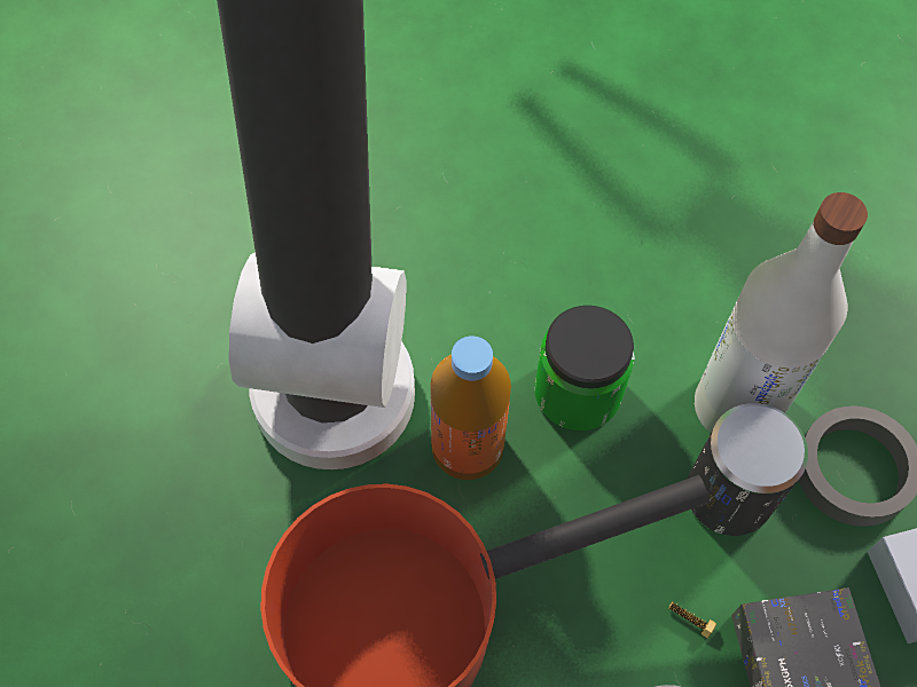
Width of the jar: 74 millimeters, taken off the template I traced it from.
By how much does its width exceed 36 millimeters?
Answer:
38 millimeters
